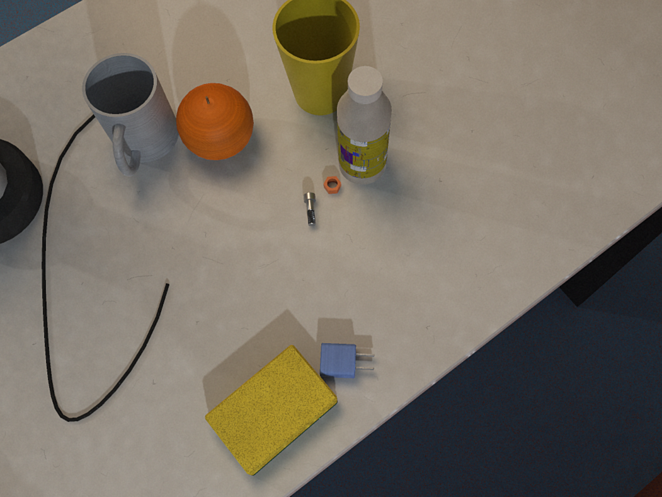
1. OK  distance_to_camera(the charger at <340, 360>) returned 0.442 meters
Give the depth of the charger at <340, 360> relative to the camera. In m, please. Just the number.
0.442
